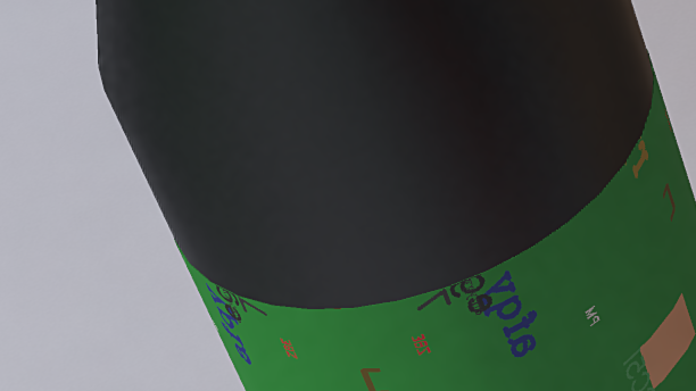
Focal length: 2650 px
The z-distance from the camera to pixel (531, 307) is 29.4cm.
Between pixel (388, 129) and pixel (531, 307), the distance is 3.1cm.
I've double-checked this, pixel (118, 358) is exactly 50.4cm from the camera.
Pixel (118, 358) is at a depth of 50.4cm.
